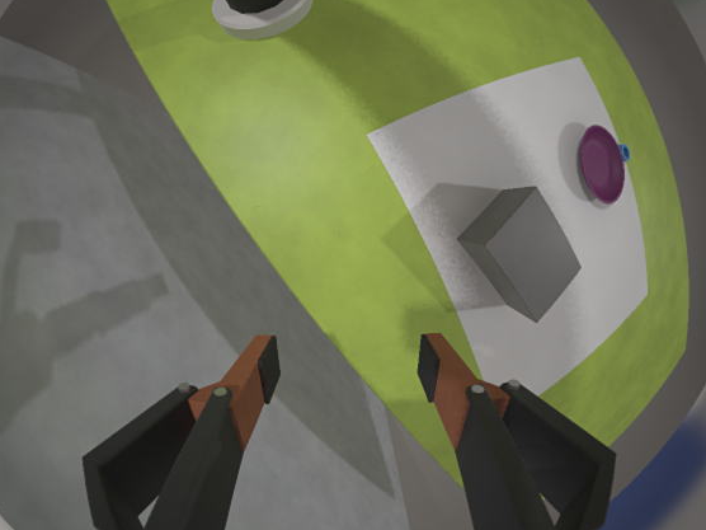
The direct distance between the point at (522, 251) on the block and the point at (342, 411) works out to 572 mm.
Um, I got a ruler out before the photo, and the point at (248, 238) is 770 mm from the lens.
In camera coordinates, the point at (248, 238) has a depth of 770 mm.
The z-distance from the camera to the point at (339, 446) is 472 mm.
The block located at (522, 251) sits 171 mm from the camera.
